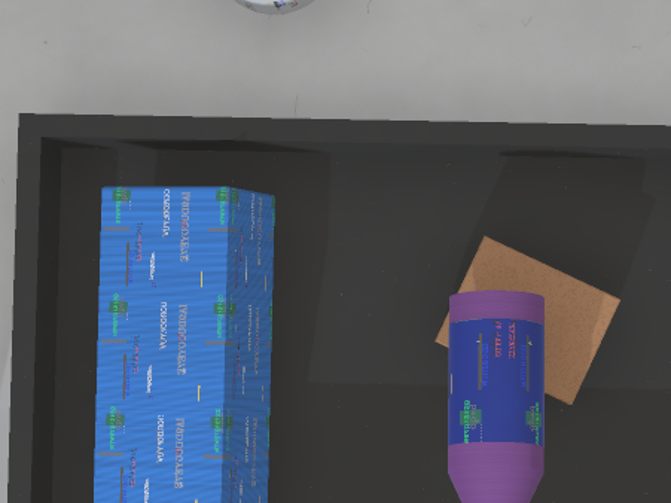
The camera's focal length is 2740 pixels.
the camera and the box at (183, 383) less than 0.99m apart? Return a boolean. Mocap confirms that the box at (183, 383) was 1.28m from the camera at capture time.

false

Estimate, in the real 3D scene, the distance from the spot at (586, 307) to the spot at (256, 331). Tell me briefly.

The Euclidean distance from the spot at (586, 307) to the spot at (256, 331) measures 0.16m.

